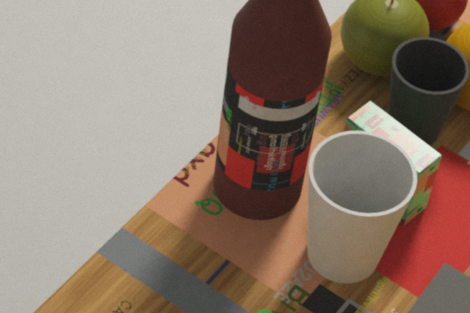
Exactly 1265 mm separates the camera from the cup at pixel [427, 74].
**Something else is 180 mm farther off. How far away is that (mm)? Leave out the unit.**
1445

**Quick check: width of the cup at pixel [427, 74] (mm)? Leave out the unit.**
62

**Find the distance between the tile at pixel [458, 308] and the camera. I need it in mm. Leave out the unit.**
1154

